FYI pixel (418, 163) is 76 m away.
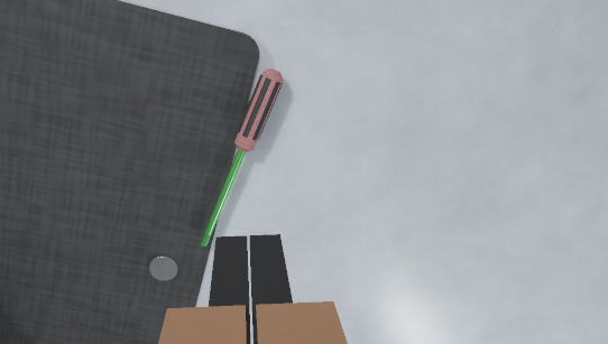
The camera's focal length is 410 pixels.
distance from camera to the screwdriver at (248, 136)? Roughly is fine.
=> approximately 0.24 m
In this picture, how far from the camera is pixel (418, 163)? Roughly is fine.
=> I think there's been a mix-up: it looks like 0.28 m, not 76 m.
